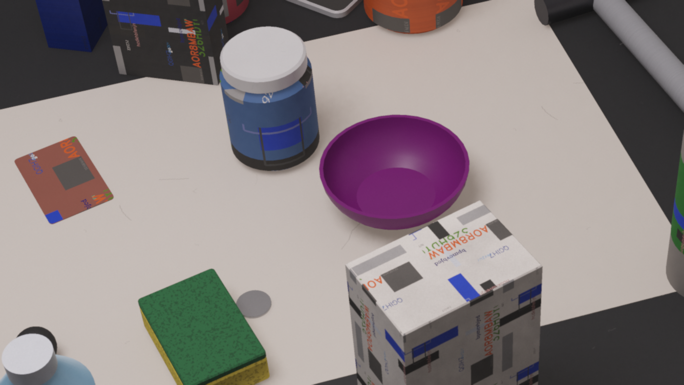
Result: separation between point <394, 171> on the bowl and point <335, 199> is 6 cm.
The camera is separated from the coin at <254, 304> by 77 cm.
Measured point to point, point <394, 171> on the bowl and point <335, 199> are 6 cm apart.
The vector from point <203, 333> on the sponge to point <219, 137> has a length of 17 cm.
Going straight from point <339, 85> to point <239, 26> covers 9 cm.
